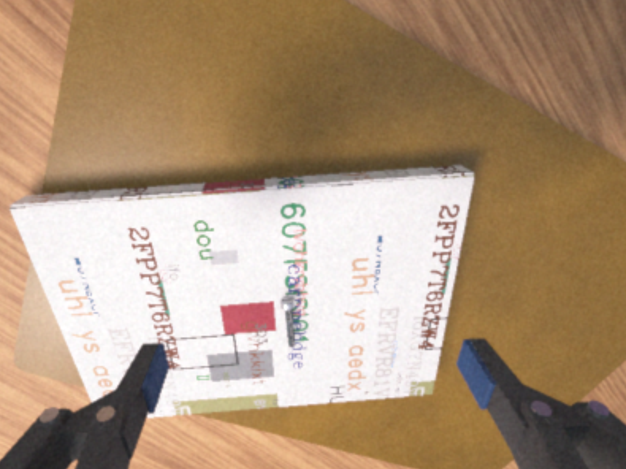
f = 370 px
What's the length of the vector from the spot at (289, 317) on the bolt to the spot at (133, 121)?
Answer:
11.6 centimetres.
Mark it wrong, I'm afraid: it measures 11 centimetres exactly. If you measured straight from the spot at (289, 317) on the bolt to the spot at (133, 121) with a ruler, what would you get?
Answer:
11 centimetres.
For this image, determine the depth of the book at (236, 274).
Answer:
16.8 centimetres.
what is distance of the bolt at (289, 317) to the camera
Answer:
17.6 centimetres.
